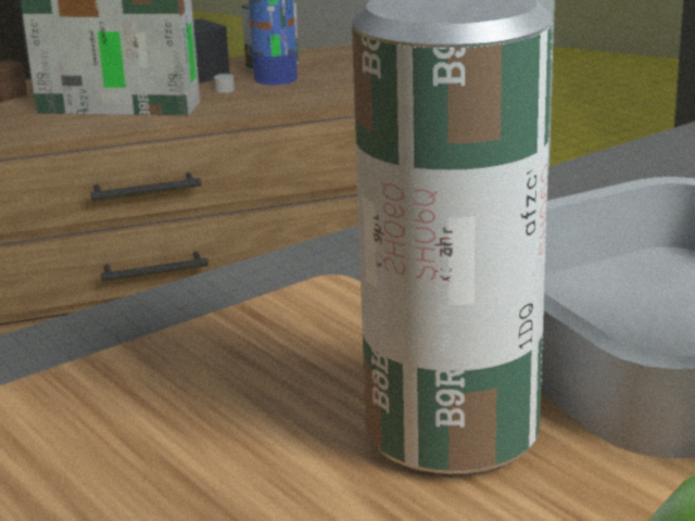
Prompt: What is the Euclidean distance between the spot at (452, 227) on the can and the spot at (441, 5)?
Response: Approximately 5.8 centimeters

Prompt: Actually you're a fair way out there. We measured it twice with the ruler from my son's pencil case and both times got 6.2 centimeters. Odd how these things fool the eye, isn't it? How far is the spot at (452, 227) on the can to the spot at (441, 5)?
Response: 6.2 centimeters

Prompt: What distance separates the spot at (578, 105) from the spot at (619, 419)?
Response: Approximately 330.3 centimeters

